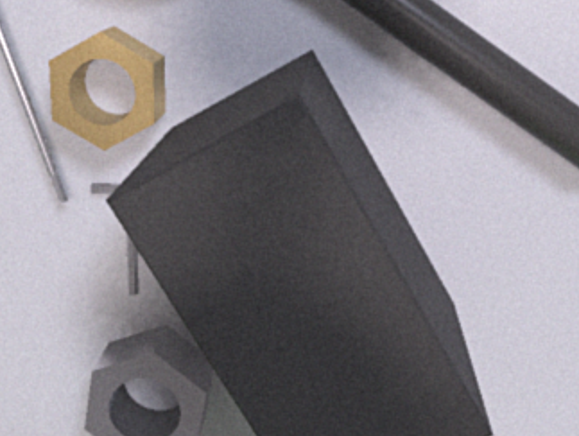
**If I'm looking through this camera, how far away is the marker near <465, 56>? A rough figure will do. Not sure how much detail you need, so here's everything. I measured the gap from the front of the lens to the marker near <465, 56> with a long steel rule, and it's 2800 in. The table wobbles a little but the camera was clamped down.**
I think there's been a mix-up: it looks like 10 in, not 2800 in.

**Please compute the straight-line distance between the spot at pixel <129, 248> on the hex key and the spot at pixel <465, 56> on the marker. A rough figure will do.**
5 in

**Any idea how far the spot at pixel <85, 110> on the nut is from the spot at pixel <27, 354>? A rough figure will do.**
4 in

